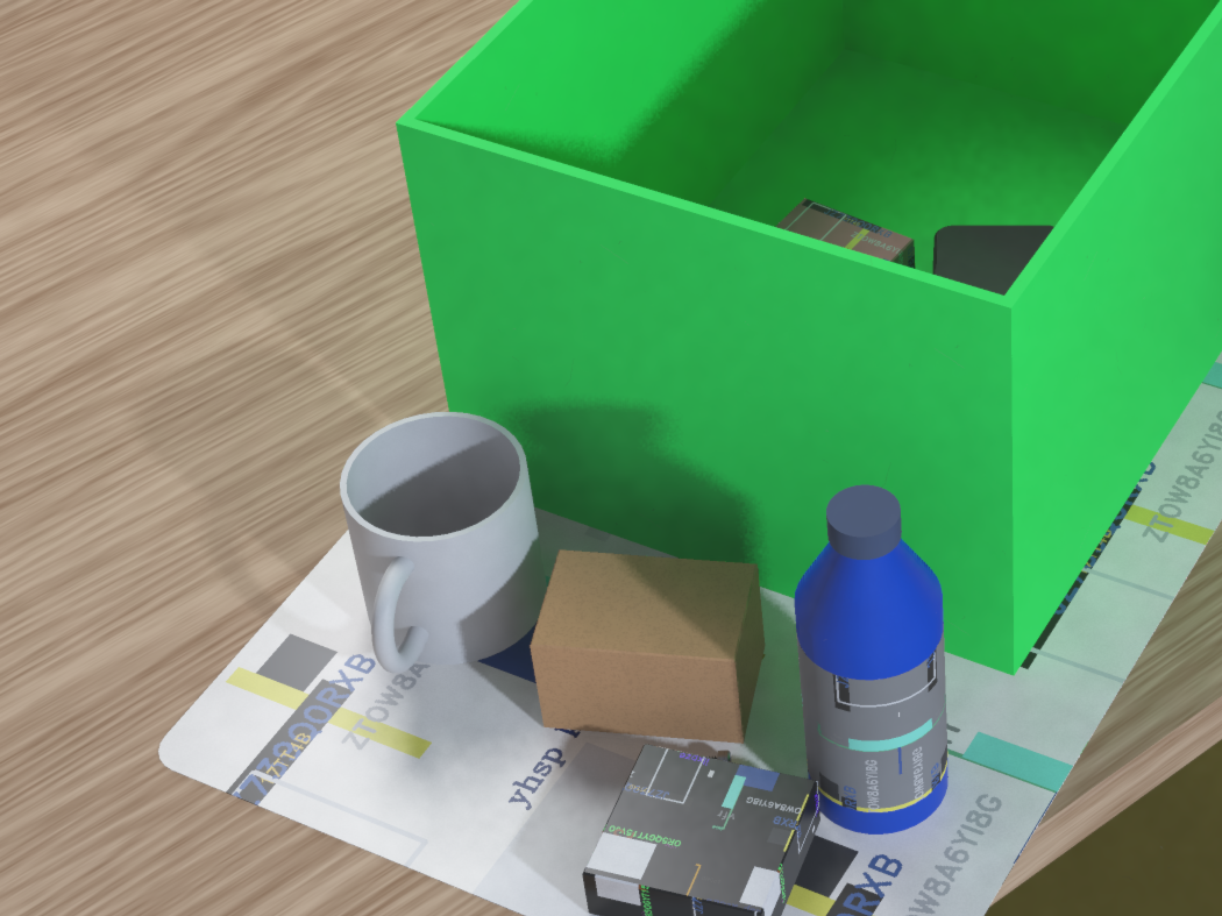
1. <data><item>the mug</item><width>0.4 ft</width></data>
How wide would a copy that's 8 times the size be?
3.2 ft
